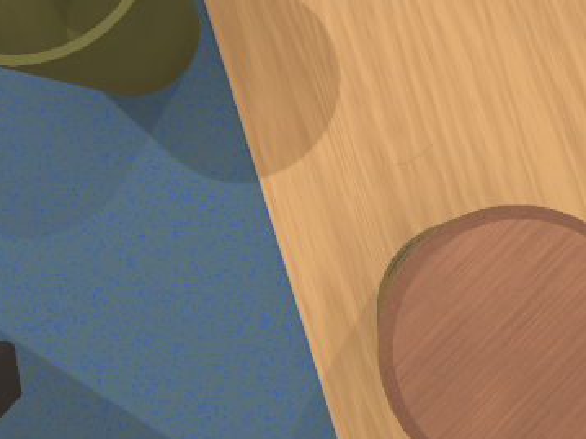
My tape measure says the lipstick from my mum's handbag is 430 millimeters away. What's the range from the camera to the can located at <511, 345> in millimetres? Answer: 162 millimeters
